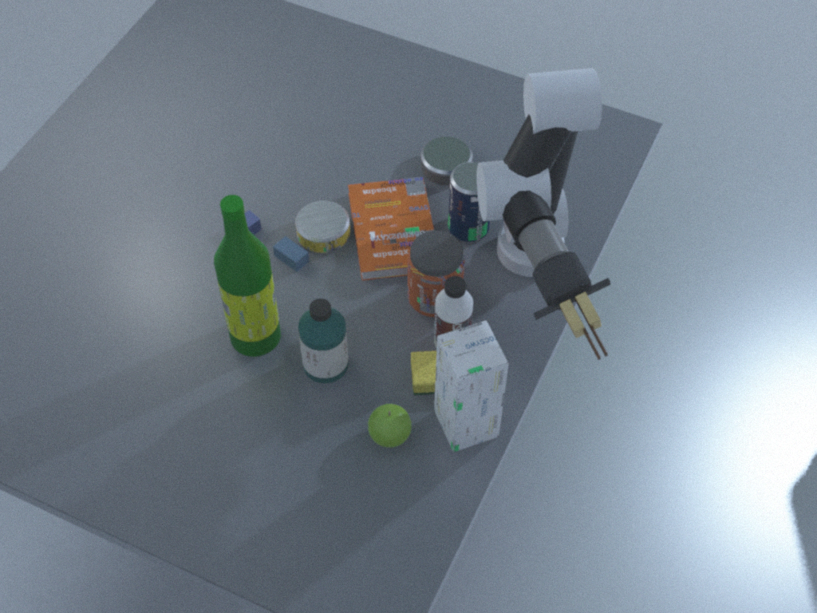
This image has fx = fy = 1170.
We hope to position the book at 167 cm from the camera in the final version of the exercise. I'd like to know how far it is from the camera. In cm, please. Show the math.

Real size ≈ 12.4 cm
Edges: (354, 233), (431, 221)
Apparent size = √((431 − 354)² + (233 − 221)²) = 78 px
Depth = focal length × real size ÷ apparent size = 1170 × 12.4 ÷ 78 = 186.0 cm
